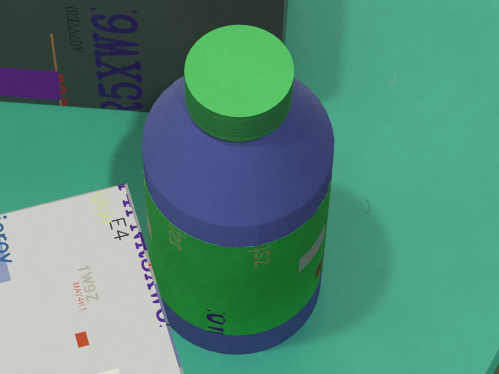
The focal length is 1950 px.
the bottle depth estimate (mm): 546
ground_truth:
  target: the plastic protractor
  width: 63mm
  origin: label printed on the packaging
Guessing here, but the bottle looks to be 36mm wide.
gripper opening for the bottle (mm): 55
